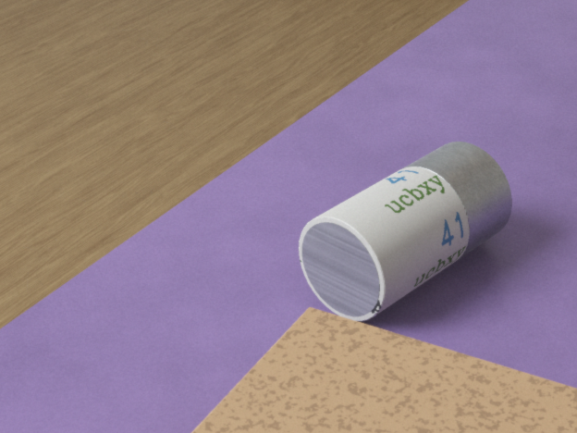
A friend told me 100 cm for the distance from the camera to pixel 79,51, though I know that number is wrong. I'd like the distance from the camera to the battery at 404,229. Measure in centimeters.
26.5
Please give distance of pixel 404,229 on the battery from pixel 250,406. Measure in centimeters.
7
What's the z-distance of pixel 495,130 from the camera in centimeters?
35.6
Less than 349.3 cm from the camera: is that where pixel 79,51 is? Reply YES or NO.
YES
